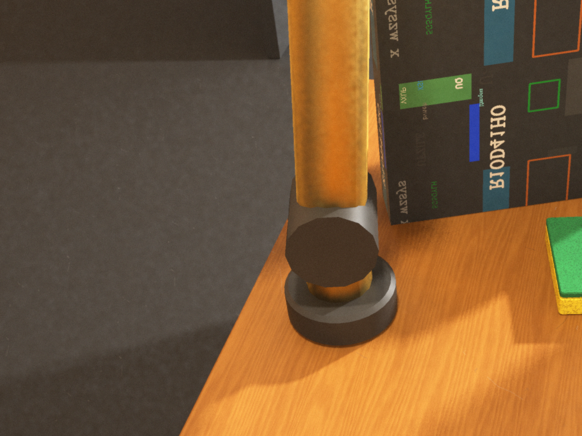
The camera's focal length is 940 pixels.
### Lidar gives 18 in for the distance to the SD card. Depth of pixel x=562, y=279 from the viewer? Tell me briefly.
Around 32 in.

